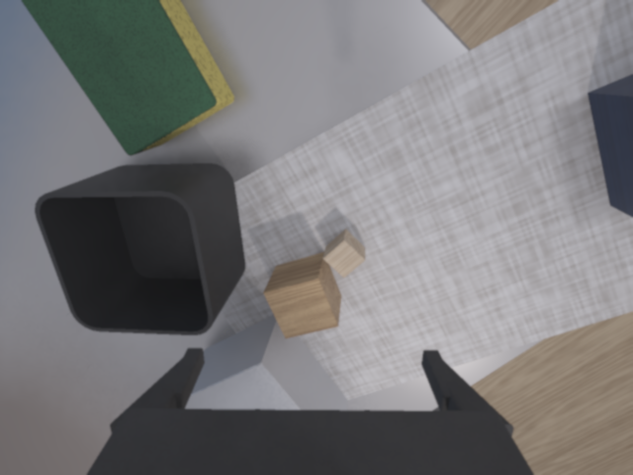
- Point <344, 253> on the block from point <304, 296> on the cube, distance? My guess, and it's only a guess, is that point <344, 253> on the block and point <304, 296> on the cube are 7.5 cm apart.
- around 4.2 cm
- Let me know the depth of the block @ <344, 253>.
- around 26.9 cm
